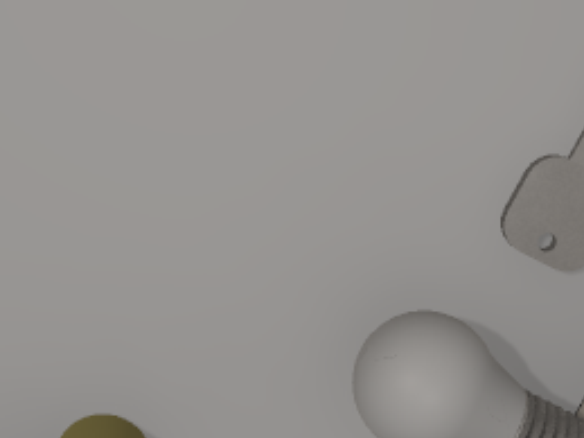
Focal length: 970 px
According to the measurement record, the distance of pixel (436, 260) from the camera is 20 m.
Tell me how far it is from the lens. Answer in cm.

About 20.2 centimeters, going by the photo. Is 20 m a typo?

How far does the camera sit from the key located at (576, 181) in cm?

19.6 centimeters

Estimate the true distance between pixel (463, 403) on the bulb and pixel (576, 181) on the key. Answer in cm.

5.2 centimeters

